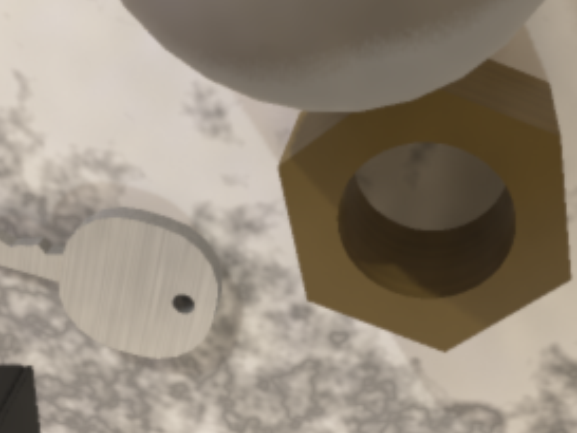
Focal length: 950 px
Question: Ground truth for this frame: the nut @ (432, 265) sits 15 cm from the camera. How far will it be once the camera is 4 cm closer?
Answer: 11 cm

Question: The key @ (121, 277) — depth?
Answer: 17 cm

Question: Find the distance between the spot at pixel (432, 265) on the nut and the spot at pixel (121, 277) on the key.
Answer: 5.6 cm

